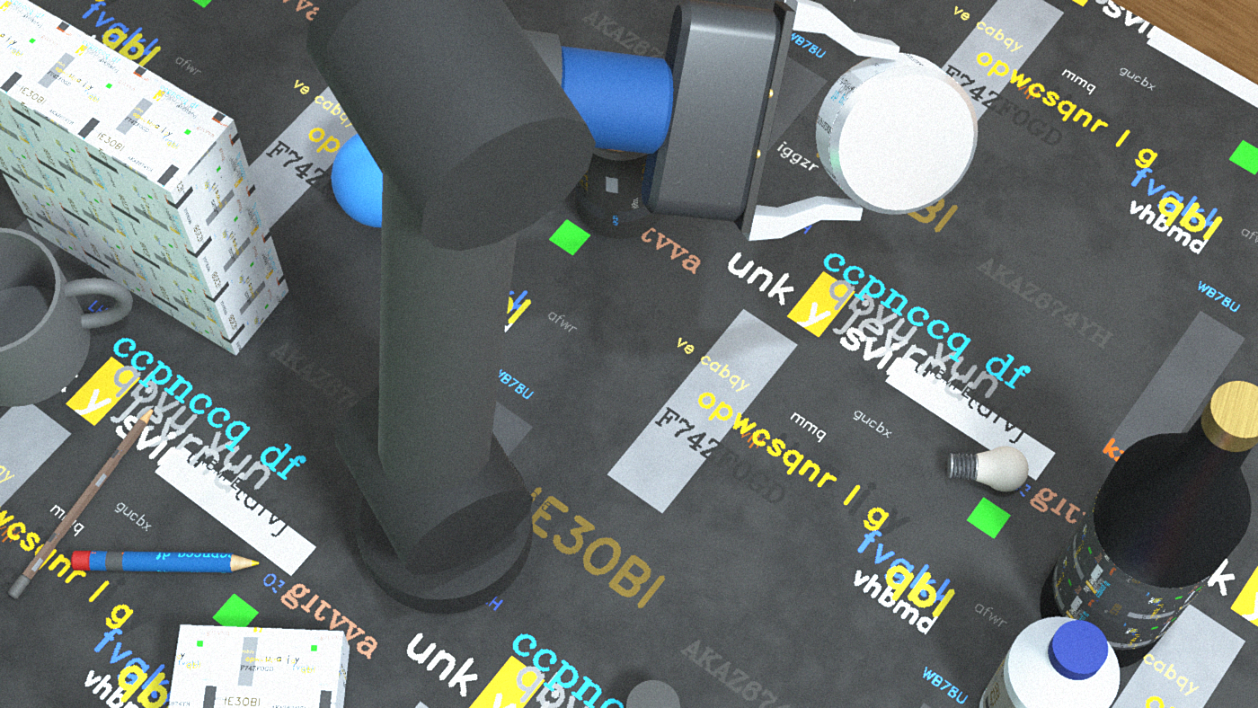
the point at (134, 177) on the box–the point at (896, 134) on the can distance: 429 mm.
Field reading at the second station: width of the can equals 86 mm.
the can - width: 86 mm.
